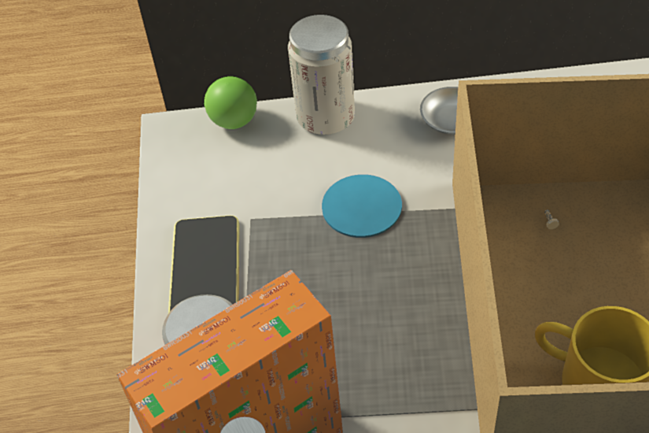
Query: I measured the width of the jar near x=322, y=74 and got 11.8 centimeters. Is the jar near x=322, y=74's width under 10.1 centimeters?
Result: No.
